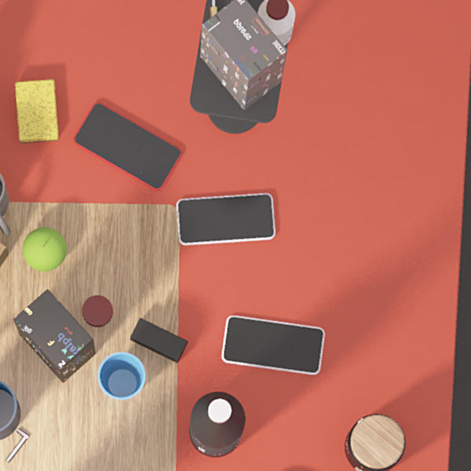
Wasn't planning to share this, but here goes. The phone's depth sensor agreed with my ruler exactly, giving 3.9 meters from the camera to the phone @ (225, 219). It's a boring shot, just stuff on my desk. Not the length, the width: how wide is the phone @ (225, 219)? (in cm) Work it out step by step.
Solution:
Distance = 390.0 cm (from the question)
Edges: (224, 196), (227, 242)
Size in pixels = sqrt((227 - 224)^2 + (242 - 196)^2) = 46 px
Focal length: about 2660 px
True size = distance * size in pixels / focal length = 390.0 * 46 / 2660 = 6.7 cm
